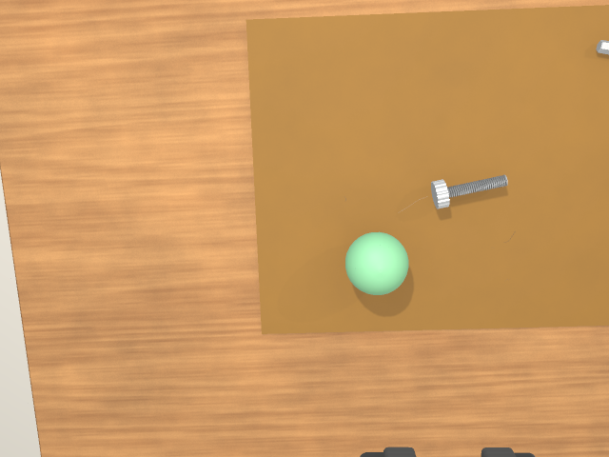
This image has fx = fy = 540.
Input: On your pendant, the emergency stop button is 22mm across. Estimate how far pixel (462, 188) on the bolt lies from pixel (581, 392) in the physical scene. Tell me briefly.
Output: Roughly 183mm.
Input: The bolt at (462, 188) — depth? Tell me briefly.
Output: Close to 370mm.
